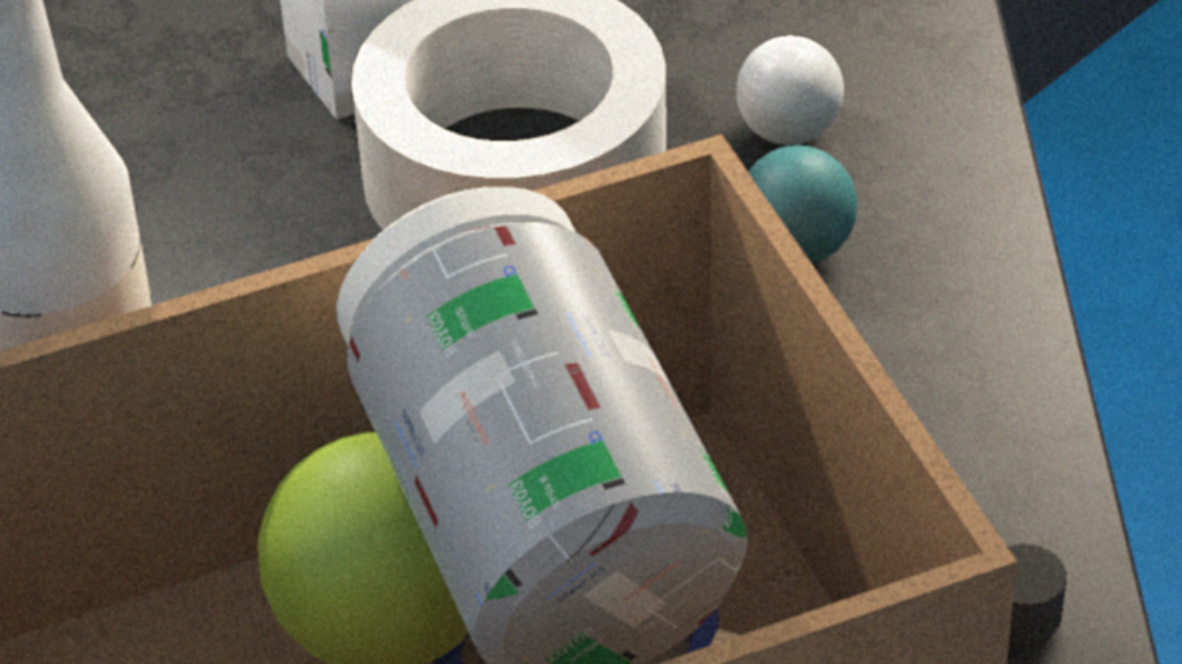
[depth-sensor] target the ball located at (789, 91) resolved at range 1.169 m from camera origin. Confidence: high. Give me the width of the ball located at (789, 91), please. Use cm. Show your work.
Depth = 116.9 cm, as given
Endpoints: (736, 91), (842, 91)
Span in the image = 842 - 736 = 106 px
Focal length: about 3170 px
True span = depth * span in the image / focal length = 116.9 * 106 / 3170 = 3.9 cm
